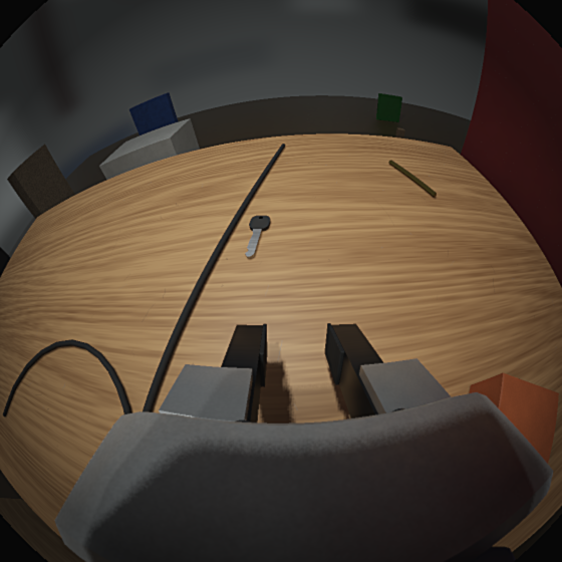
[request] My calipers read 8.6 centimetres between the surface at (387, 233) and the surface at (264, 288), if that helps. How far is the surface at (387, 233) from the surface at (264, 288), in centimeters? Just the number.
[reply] 8.6
